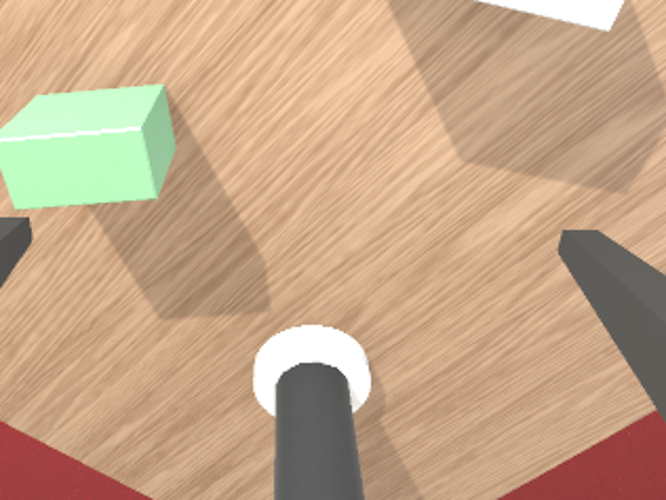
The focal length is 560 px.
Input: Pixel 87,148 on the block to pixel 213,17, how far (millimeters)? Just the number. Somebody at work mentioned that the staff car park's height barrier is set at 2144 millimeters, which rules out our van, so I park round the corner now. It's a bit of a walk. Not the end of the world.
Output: 102
